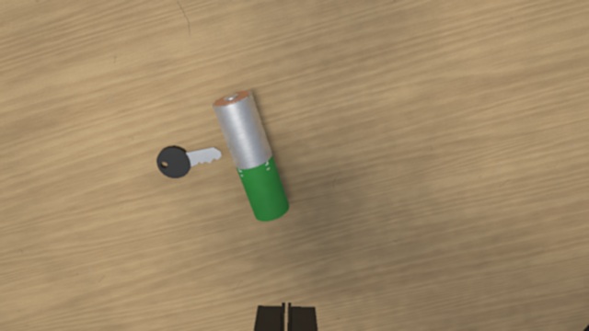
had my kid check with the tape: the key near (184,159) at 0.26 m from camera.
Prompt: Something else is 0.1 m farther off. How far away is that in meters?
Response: 0.36

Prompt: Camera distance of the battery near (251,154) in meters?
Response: 0.24

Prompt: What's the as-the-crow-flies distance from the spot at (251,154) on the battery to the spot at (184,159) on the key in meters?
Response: 0.05

